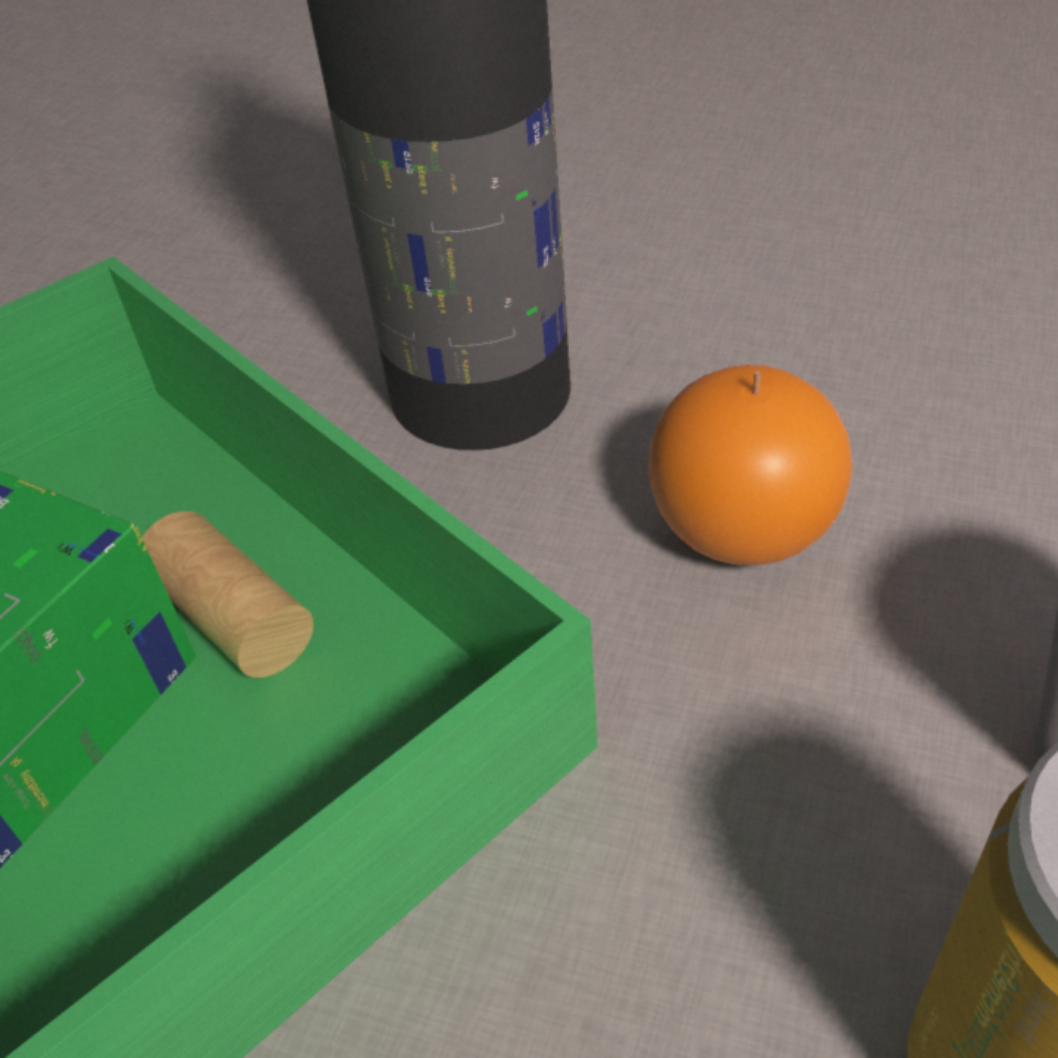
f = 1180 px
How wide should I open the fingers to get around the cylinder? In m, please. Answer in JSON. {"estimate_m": 0.031}
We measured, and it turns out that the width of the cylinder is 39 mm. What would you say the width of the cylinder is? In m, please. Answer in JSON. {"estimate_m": 0.039}
